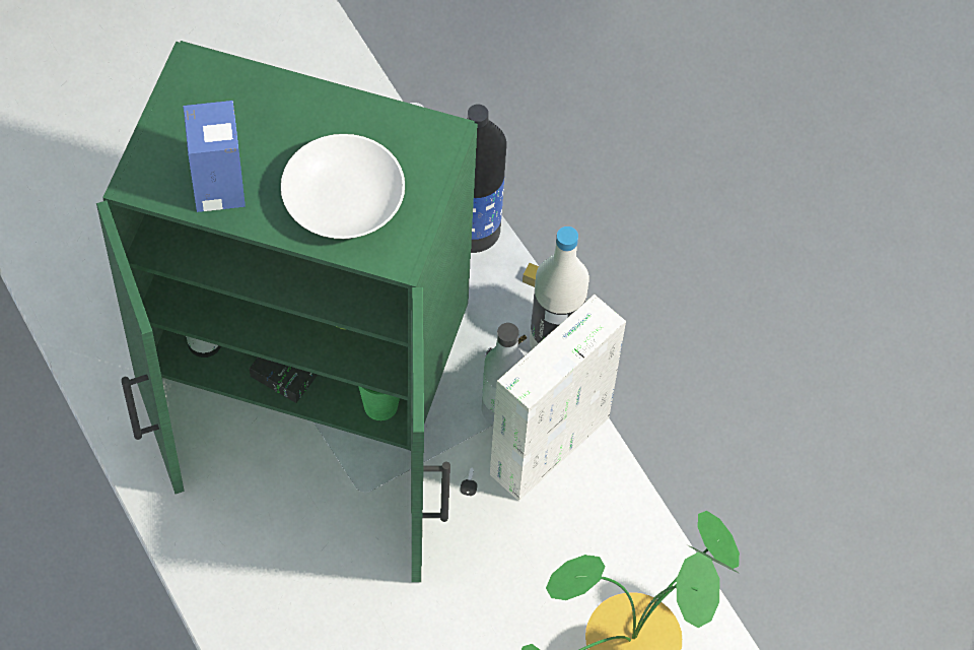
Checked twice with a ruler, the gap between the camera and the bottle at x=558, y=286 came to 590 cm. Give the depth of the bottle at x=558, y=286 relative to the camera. 590 cm
